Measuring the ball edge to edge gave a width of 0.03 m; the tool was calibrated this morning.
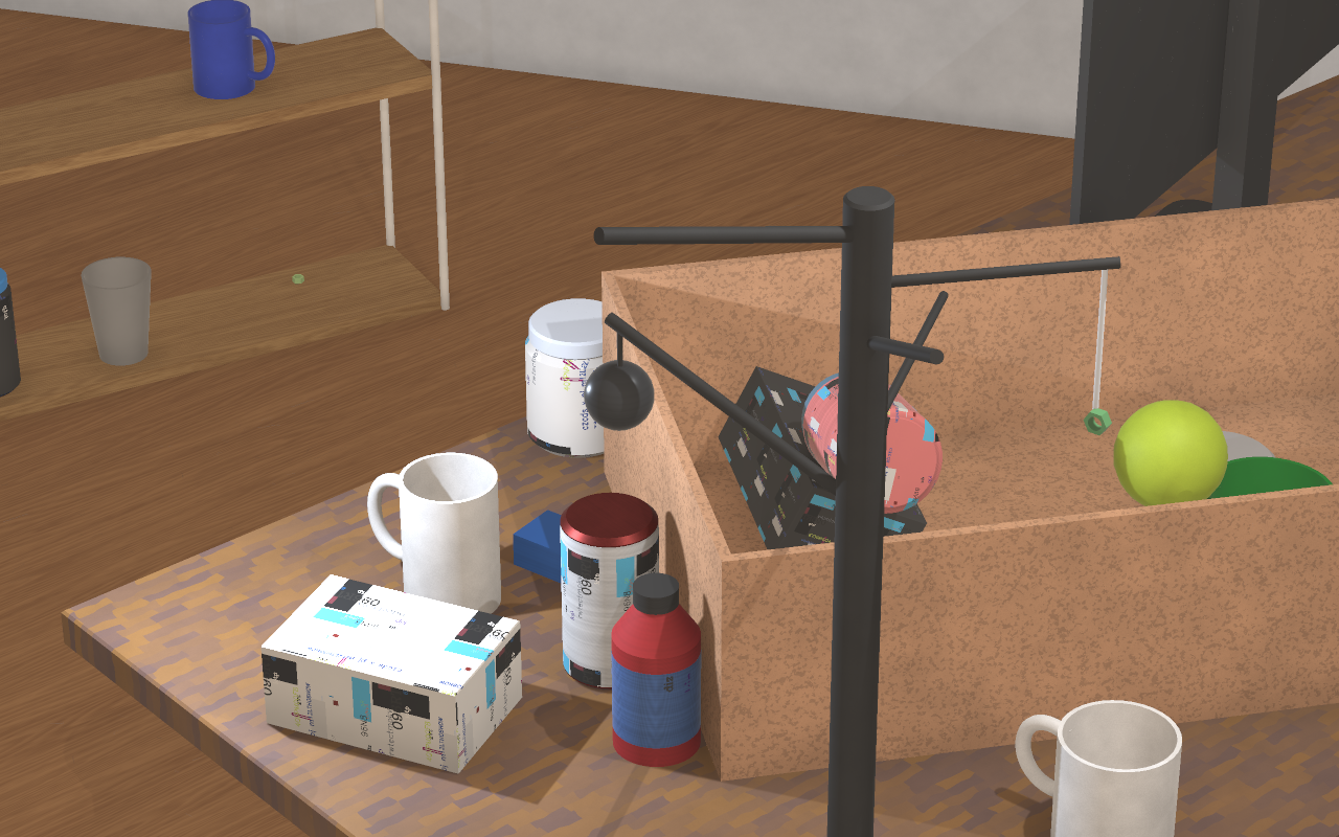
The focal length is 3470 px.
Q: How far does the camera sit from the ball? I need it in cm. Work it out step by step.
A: True span ≈ 3.0 cm (as stated)
Endpoints: (594, 420), (644, 370)
Span in the image = √((644 − 594)² + (420 − 370)²) = 71 px
Distance from the camera = focal length × true span ÷ span in the image = 3470 × 3.0 ÷ 71 = 146.6 cm
